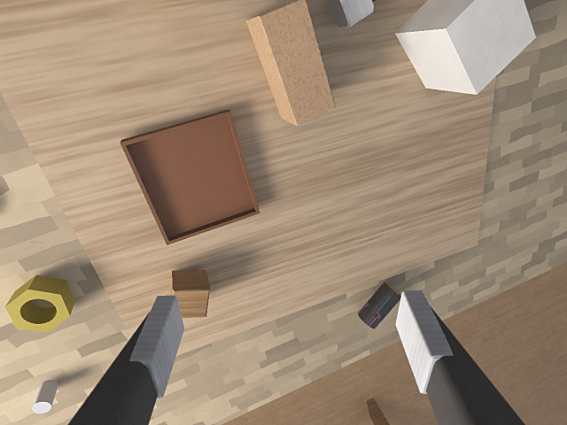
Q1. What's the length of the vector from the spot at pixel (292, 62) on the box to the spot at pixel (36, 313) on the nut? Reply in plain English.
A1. From the spot at pixel (292, 62) on the box to the spot at pixel (36, 313) on the nut it is 286 mm.

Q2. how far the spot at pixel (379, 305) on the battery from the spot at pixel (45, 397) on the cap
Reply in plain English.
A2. The distance from the spot at pixel (379, 305) on the battery to the spot at pixel (45, 397) on the cap is 337 mm.

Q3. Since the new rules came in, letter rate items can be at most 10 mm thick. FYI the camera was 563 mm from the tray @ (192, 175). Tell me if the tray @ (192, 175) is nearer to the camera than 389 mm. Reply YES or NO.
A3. NO

